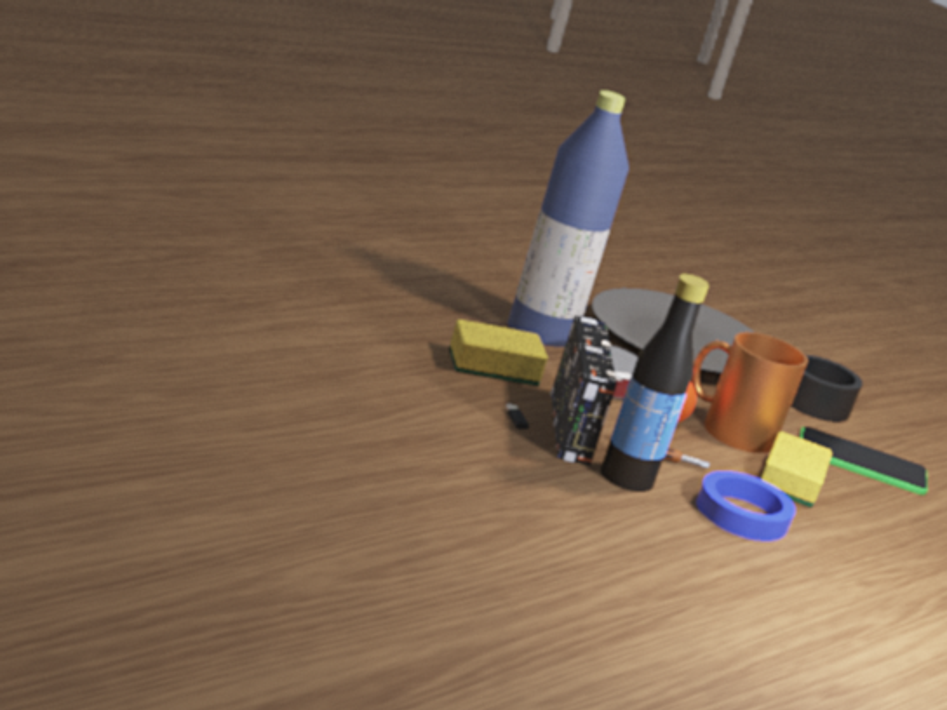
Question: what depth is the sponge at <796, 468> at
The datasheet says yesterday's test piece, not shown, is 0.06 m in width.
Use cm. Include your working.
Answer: True size ≈ 6.2 cm
Edges: (768, 459), (821, 479)
Size in the image = √((821 - 768)² + (479 - 459)²) = 57 px
Focal length ≈ 1580 px
Distance = focal length · true size / size in the image = 1580 · 6.2 / 57 = 171.9 cm
